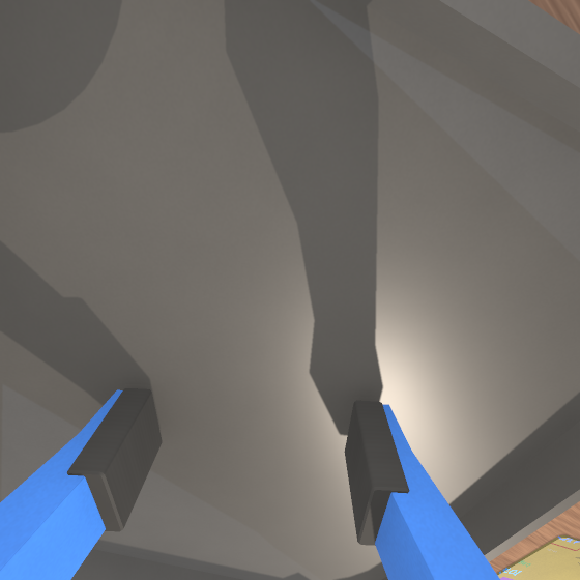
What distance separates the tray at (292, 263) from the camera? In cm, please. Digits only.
8.1
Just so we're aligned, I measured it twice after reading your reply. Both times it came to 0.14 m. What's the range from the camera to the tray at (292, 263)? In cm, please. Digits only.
14
